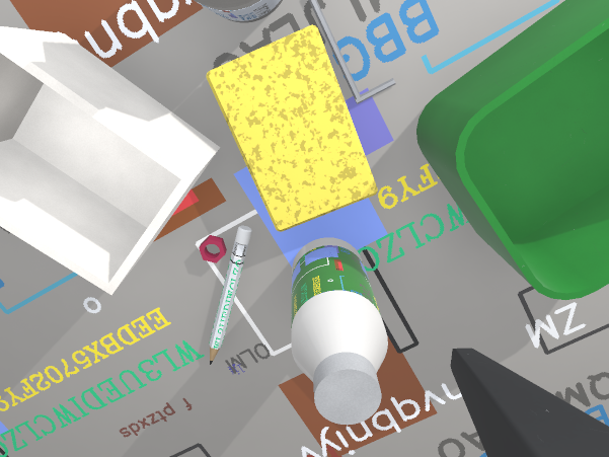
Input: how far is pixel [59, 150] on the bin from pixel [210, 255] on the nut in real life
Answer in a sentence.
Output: In the real scene, pixel [210, 255] on the nut and pixel [59, 150] on the bin are separated by 4.7 inches, point to point.
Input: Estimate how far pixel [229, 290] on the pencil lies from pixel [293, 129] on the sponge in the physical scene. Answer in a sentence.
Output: The distance from pixel [293, 129] on the sponge to pixel [229, 290] on the pencil is 4.9 inches.
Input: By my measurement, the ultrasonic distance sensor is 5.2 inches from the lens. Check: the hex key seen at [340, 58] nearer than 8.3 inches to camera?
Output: no
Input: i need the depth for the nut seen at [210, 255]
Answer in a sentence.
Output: The nut seen at [210, 255] is at a depth of 13 inches.
